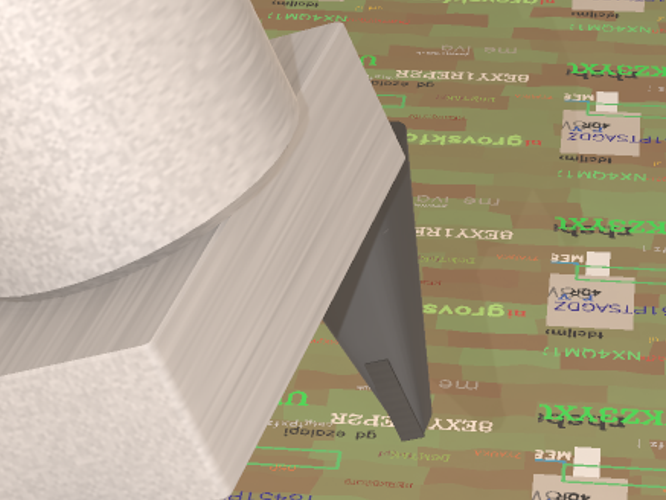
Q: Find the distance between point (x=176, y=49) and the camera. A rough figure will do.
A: 44 centimeters
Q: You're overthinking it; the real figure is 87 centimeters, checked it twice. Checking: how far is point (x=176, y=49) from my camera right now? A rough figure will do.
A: 87 centimeters
